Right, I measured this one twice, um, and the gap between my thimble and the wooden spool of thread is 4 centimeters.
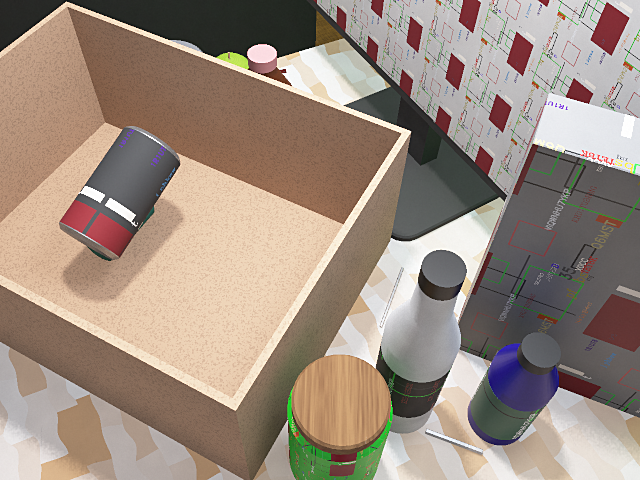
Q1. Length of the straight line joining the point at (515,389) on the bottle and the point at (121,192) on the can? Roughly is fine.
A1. 39 centimeters.

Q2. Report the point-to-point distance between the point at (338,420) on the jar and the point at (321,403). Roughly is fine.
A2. 2 centimeters.

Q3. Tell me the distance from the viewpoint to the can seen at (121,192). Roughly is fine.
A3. 62 centimeters.

